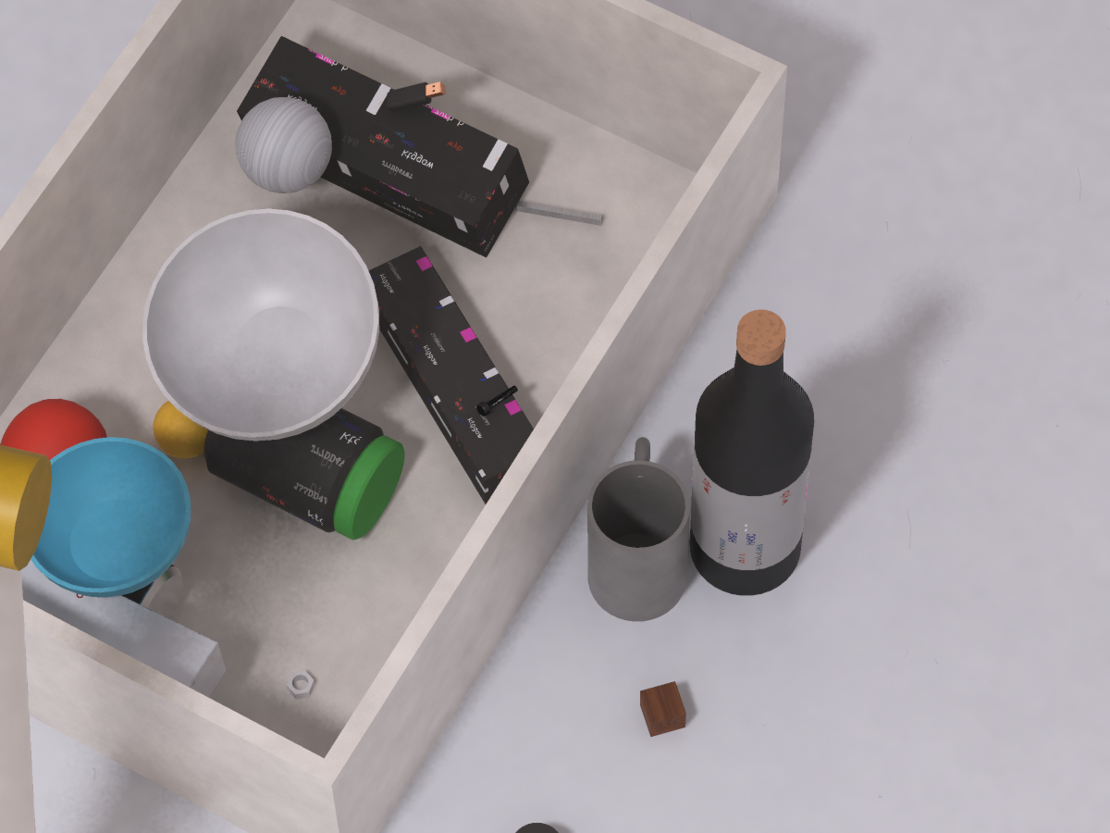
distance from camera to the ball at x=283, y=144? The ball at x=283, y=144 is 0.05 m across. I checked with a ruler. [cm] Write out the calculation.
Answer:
True size = 5.0 cm, as given
Opposite edges: (236, 145), (331, 145)
Size in pixels = 331 - 236 = 95 px
Focal length ~ 3930 px
Depth = focal length * true size / size in pixels = 3930 * 5.0 / 95 = 206.8 cm
